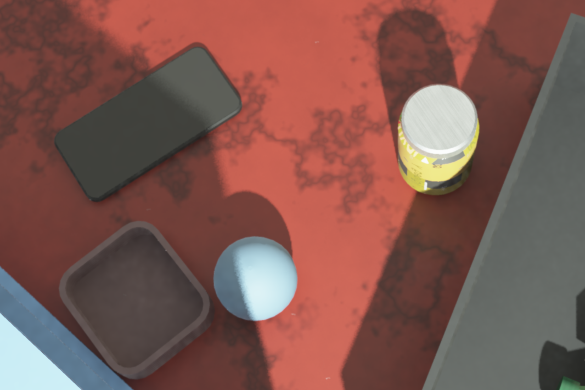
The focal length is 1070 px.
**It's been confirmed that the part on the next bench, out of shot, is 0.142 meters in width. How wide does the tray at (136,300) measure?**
0.095 meters.

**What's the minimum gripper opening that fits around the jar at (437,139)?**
0.06 meters.

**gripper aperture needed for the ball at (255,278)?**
0.065 meters.

